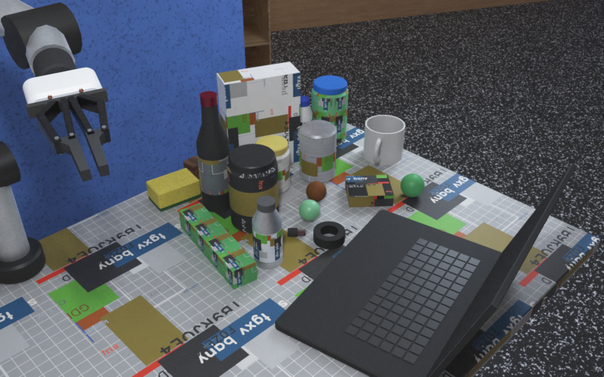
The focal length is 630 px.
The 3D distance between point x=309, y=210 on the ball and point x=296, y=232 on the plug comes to 51mm.
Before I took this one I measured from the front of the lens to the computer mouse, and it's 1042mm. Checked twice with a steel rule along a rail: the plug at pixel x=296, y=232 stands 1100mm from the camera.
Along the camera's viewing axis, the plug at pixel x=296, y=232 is 1100mm out.
